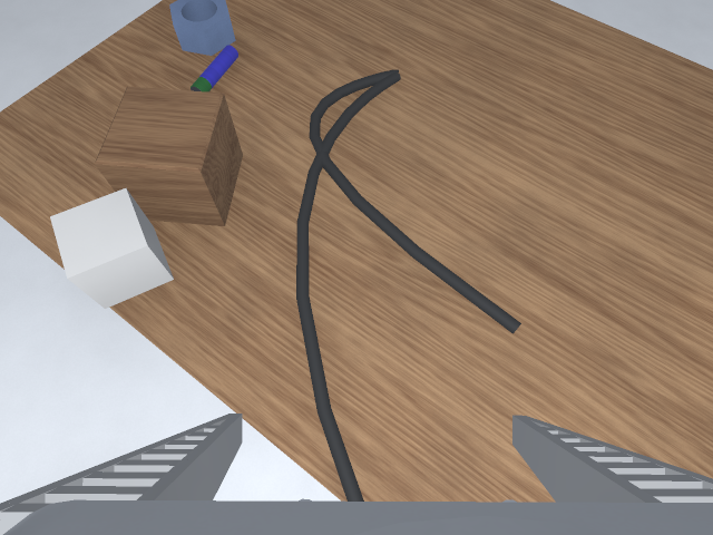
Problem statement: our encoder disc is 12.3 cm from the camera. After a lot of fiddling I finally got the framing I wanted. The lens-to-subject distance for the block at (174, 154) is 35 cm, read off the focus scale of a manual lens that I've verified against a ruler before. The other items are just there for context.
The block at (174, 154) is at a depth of 35 cm.
